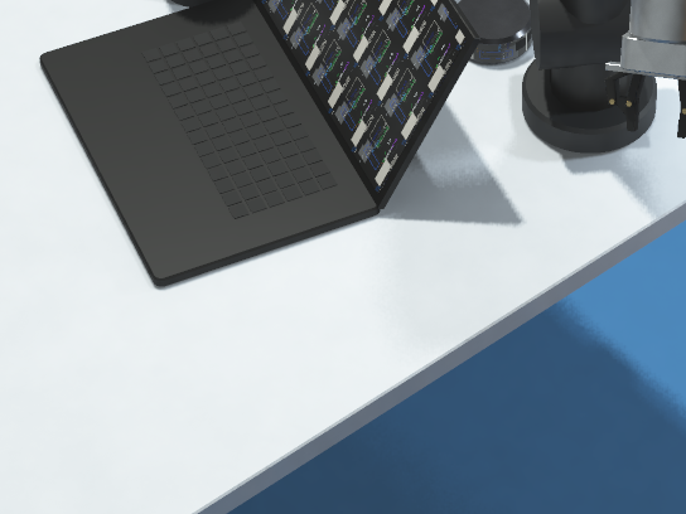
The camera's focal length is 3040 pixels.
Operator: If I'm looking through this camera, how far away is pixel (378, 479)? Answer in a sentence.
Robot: Pixel (378, 479) sits 3.7 meters from the camera.
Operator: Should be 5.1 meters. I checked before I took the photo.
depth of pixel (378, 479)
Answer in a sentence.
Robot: The depth of pixel (378, 479) is 5.1 meters.
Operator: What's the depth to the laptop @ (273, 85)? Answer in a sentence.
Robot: The depth at the laptop @ (273, 85) is 4.34 meters.
